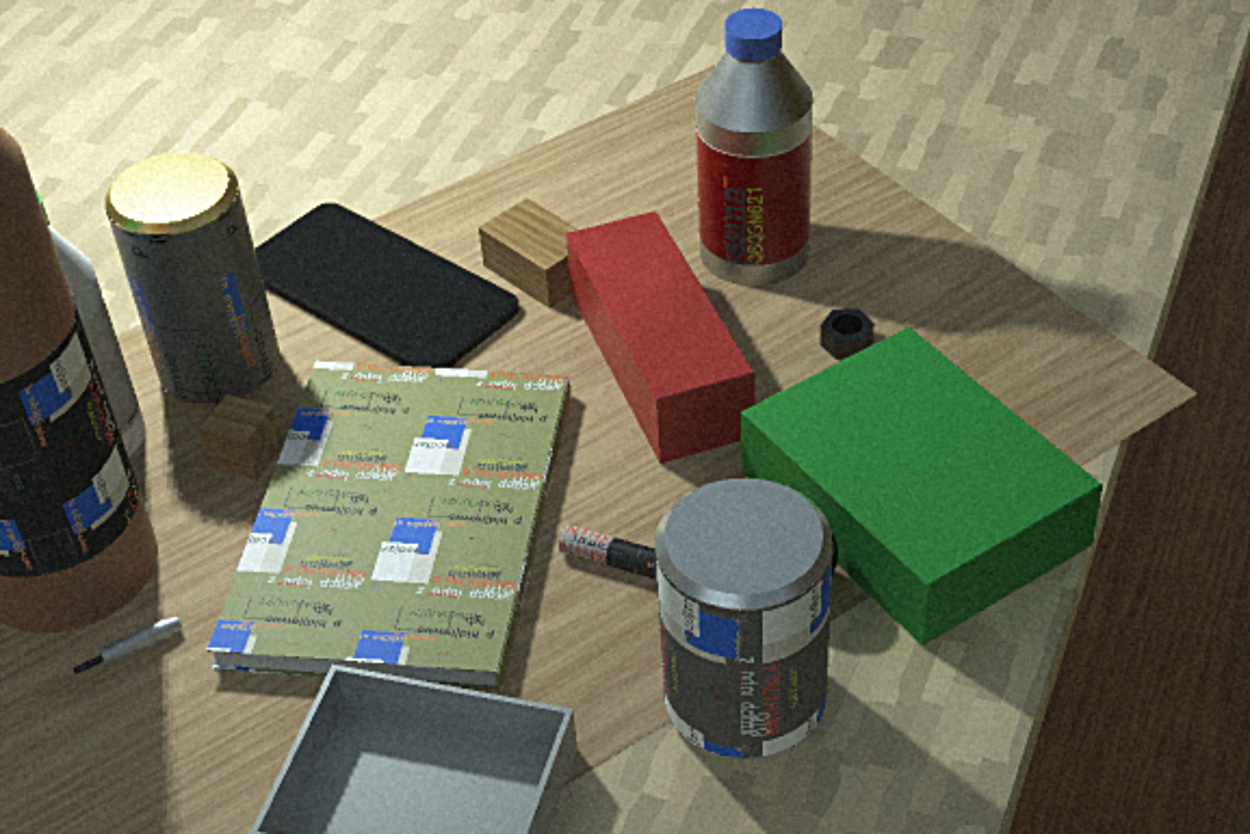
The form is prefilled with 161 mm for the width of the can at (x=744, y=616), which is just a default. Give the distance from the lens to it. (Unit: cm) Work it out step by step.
True size ≈ 7.1 cm
Edges: (659, 618), (828, 618)
Size in pixels = 828 - 659 = 169 px
Focal length ≈ 1880 px
Distance = focal length * true size / size in pixels = 1880 * 7.1 / 169 = 79.0 cm
